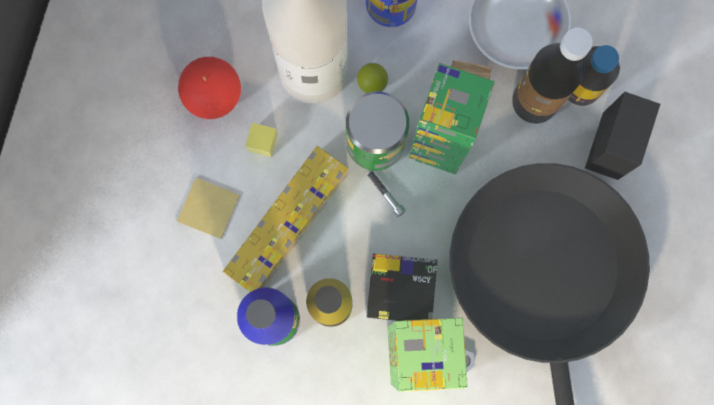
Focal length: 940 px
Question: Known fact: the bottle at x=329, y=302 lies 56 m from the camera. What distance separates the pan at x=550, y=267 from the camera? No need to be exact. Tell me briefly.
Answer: Approximately 1.16 m.

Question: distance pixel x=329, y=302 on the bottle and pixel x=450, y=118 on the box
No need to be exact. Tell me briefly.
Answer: Around 0.24 m.

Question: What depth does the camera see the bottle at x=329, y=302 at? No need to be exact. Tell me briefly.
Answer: Roughly 1.02 m. The 56 m figure must have the wrong number or unit.

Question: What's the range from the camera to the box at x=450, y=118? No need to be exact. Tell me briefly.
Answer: Depth: 0.99 m.

